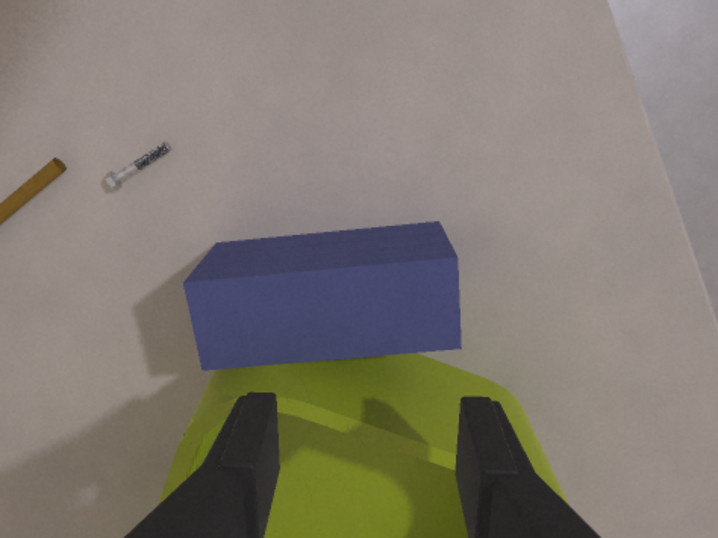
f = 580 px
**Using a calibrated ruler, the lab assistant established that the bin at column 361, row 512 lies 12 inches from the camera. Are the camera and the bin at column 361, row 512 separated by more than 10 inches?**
Yep

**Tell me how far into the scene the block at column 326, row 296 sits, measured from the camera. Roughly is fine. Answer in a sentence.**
The block at column 326, row 296 is at a depth of 8 inches.

